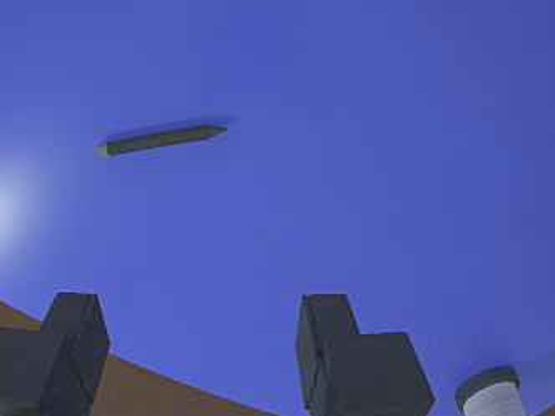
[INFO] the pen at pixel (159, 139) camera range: 24 cm
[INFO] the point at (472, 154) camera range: 26.1 cm
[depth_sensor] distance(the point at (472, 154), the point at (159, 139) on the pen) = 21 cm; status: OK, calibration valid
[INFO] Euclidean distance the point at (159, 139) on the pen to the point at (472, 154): 21 cm
